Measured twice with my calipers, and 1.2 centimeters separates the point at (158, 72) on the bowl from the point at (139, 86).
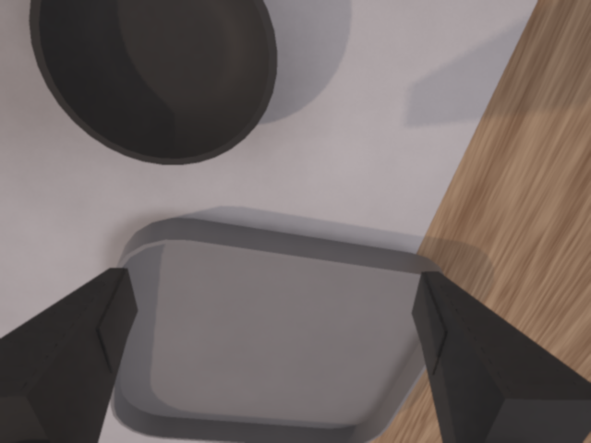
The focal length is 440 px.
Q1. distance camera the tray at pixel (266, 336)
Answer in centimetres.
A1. 32.7 centimeters

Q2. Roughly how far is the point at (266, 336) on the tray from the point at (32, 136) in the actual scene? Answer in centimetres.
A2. 20 centimeters

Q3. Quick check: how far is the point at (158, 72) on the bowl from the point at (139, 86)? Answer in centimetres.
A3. 1.2 centimeters

